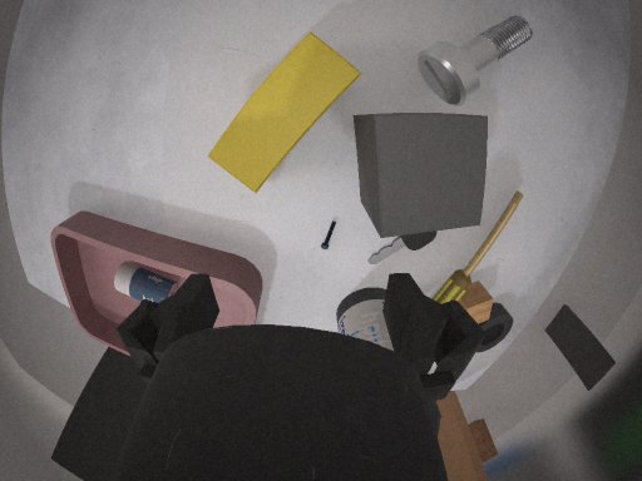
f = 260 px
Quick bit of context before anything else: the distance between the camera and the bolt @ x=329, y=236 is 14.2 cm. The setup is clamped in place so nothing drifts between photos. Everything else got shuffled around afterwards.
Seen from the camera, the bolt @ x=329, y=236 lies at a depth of 14.2 cm.
